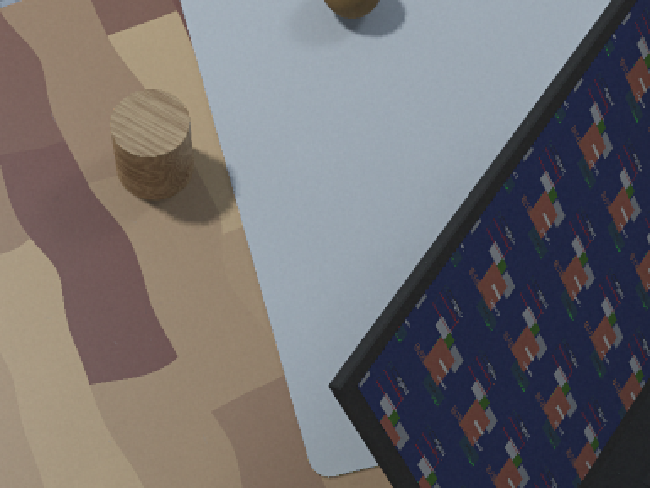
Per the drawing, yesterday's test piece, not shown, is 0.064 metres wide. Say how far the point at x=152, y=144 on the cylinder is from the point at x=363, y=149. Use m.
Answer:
0.141
